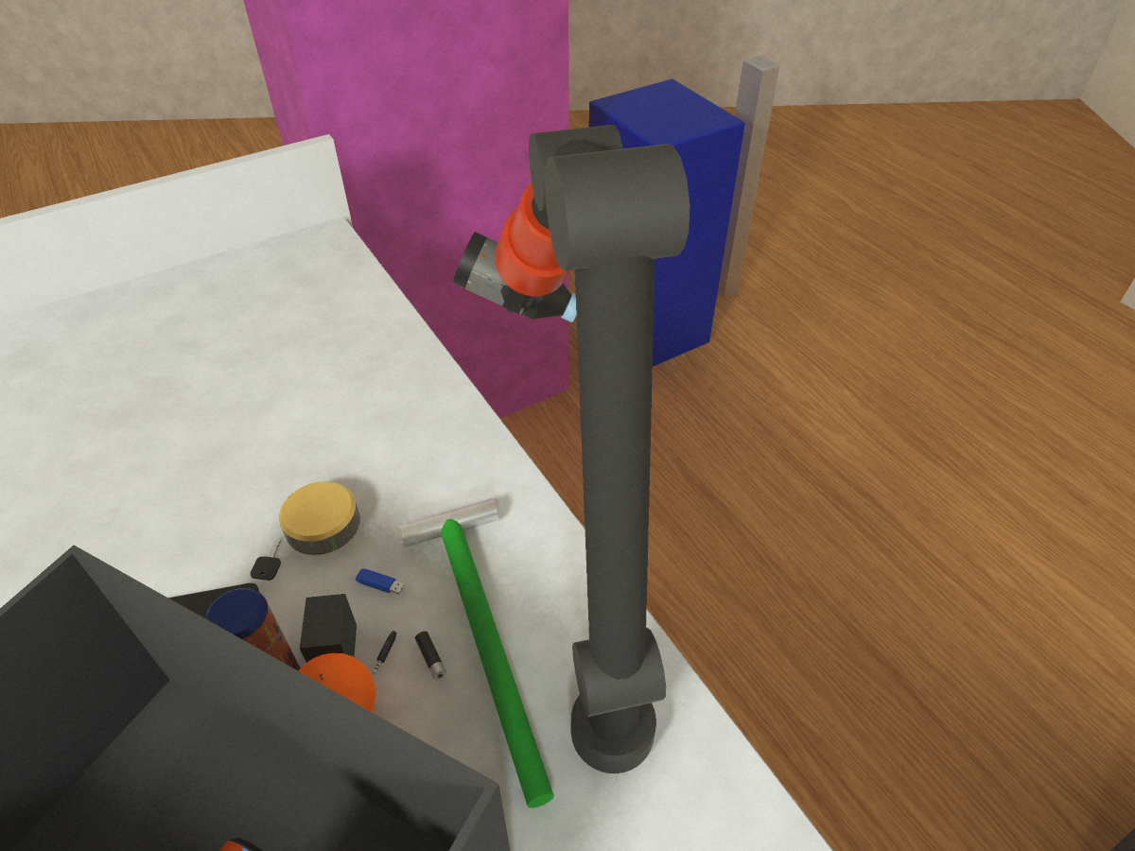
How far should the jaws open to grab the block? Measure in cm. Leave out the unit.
5.3
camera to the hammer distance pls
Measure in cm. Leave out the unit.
80.6
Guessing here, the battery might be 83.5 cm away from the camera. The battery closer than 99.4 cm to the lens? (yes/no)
yes
